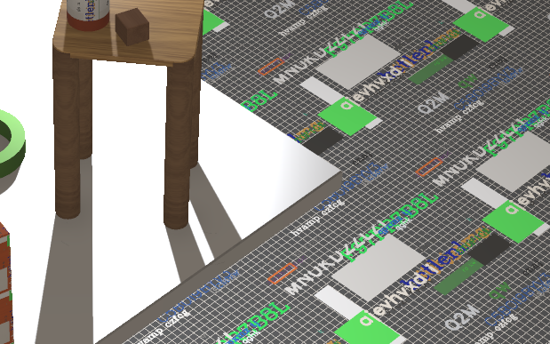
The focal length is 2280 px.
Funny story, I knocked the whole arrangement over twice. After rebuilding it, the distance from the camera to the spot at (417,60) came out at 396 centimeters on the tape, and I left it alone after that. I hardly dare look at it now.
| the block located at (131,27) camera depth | 249 centimeters |
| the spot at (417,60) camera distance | 396 centimeters |
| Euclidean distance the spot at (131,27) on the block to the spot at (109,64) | 39 centimeters |
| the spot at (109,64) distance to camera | 287 centimeters |
